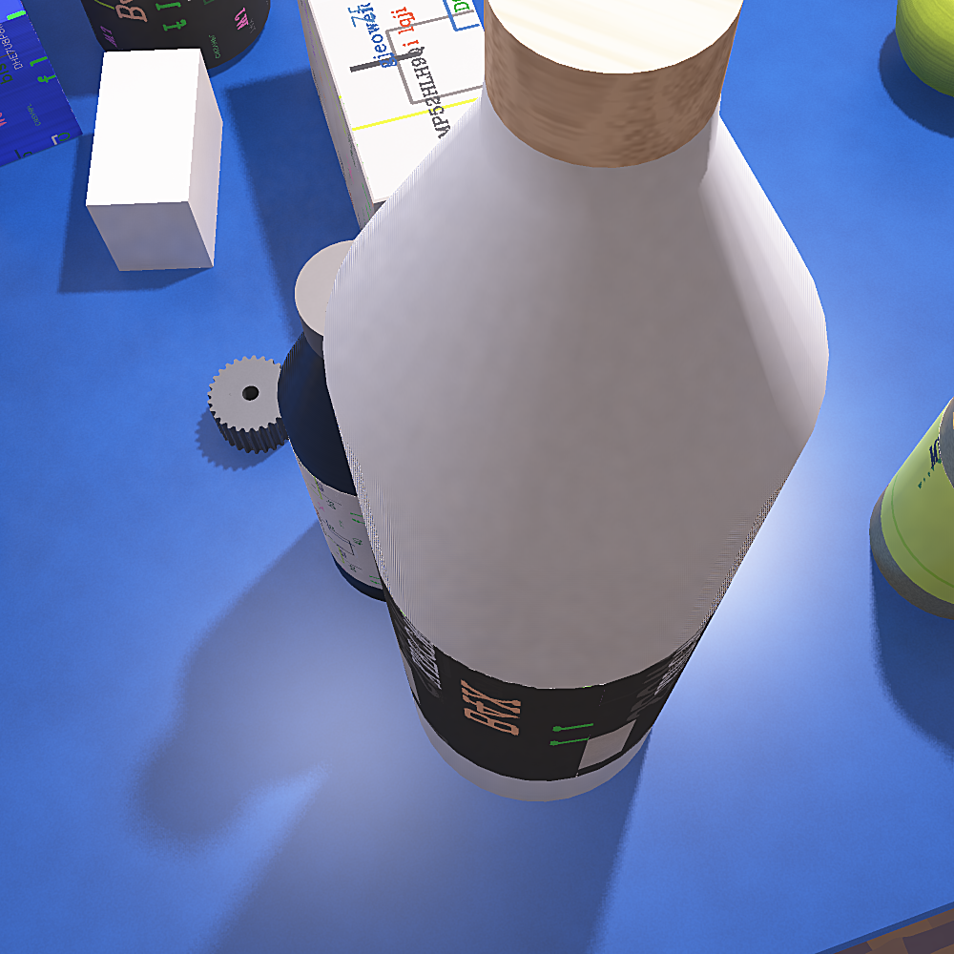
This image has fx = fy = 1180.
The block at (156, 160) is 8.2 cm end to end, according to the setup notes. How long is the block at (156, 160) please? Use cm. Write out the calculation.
True span ≈ 8.2 cm (your figure)
No estimate is needed, so the answer is 8.2 cm.
